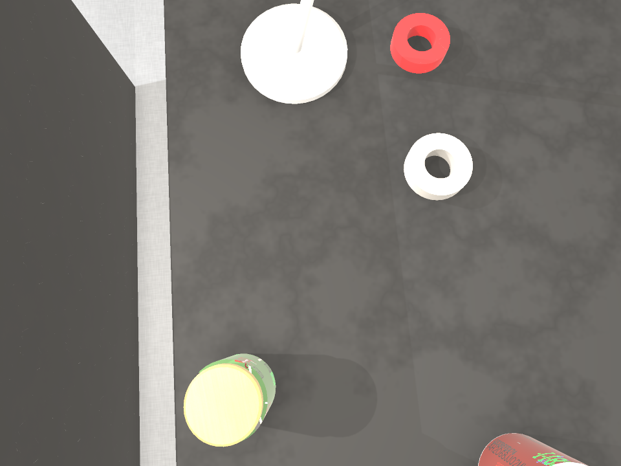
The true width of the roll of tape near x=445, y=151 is 72 millimetres.
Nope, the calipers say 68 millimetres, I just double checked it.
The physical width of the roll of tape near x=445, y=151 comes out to 68 millimetres.
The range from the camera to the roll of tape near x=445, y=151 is 473 millimetres.
